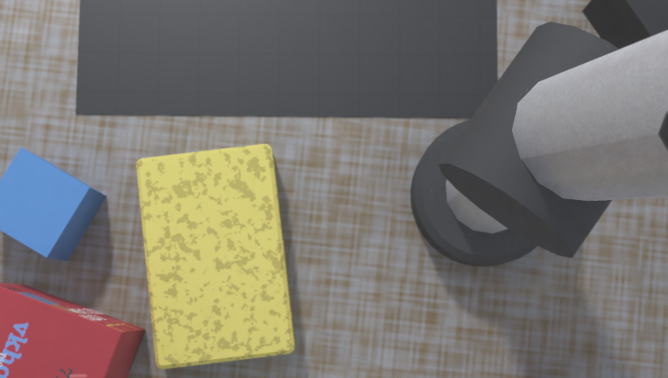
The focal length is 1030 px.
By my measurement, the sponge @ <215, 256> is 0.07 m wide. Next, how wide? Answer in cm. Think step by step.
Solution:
Actual span = 7.0 cm (given)
Answer: 7.0 cm
